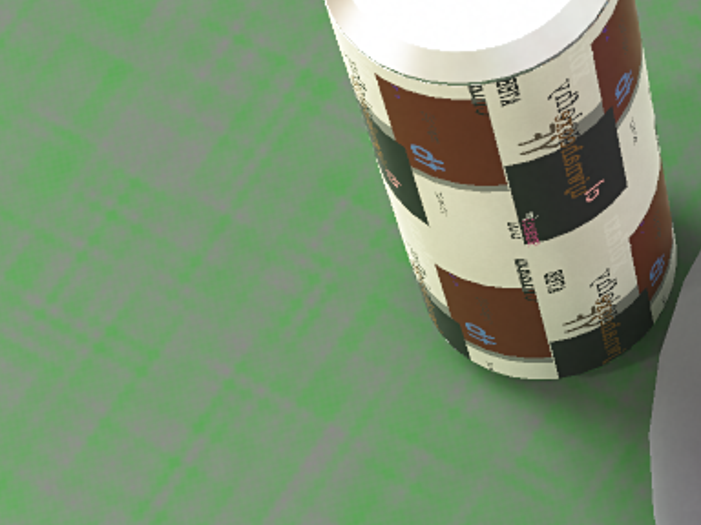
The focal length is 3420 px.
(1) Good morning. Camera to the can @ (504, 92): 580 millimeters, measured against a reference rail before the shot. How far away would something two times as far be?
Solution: 1160 millimeters.
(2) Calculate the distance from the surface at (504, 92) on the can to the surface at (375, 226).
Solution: 137 millimeters.
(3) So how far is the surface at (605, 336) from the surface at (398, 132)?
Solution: 92 millimeters.
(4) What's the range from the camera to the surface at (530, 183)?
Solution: 611 millimeters.
